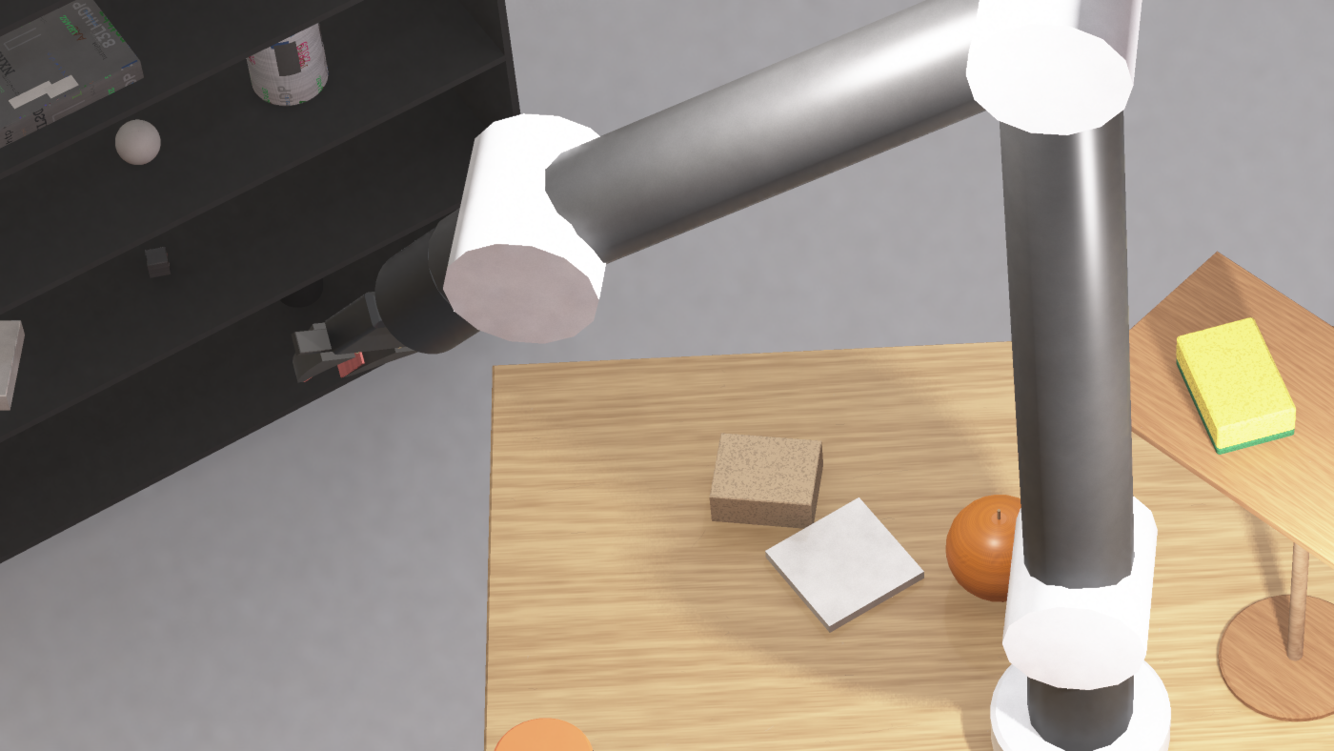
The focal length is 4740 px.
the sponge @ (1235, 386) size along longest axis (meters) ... 0.09
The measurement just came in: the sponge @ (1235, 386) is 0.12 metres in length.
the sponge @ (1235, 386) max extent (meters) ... 0.12
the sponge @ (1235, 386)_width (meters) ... 0.08
